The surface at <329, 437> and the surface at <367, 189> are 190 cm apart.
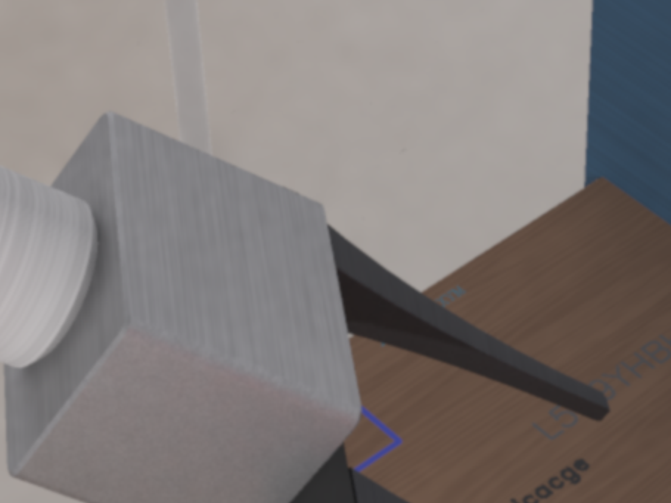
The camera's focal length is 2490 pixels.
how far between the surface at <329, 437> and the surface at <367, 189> 190 cm.
